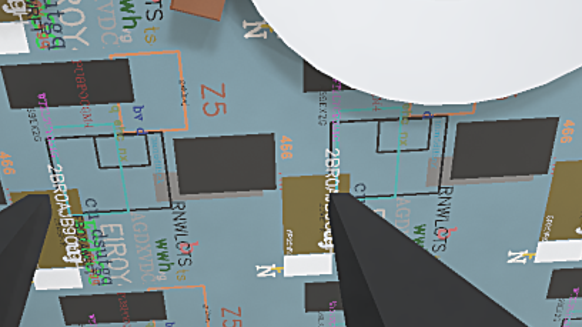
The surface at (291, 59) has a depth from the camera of 12.7 inches.
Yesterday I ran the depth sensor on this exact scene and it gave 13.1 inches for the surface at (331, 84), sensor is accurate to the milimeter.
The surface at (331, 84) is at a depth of 13.1 inches.
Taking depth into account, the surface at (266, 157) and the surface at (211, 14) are 3.9 inches apart.
